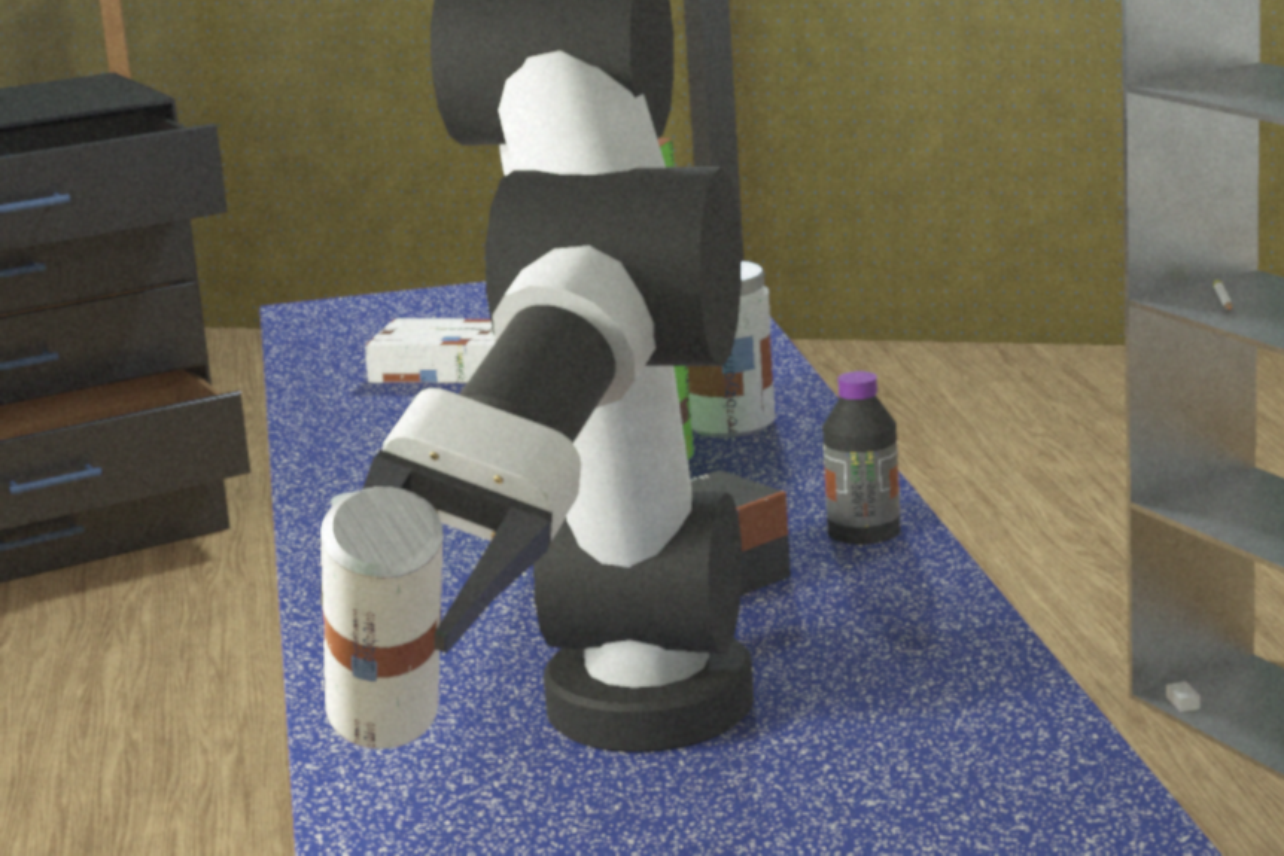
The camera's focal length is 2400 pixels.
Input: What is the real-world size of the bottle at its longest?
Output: 5.3 inches
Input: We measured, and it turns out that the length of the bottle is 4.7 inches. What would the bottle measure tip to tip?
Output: 4.7 inches
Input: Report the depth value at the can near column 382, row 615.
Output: 37 inches
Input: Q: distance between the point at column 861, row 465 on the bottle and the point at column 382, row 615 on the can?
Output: 29 inches
